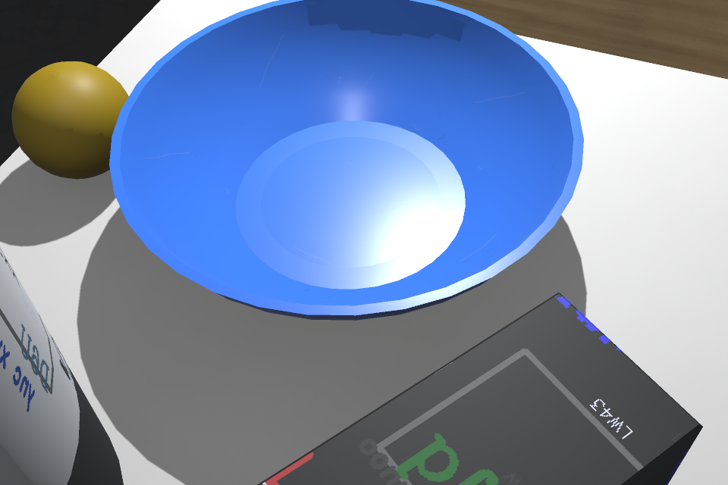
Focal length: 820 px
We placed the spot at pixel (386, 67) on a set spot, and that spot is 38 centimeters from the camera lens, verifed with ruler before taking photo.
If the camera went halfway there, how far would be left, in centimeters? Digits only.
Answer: 19
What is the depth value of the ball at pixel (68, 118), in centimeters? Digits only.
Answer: 33.2
